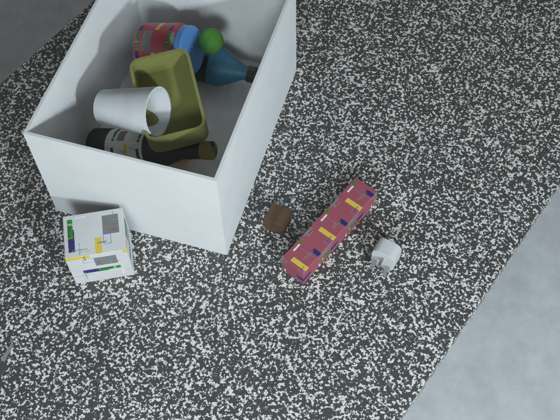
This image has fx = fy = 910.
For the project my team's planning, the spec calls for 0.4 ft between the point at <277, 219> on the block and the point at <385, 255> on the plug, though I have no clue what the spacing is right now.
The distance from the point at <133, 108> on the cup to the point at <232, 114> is 0.9 ft.
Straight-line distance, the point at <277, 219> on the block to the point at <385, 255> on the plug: 0.6 ft.
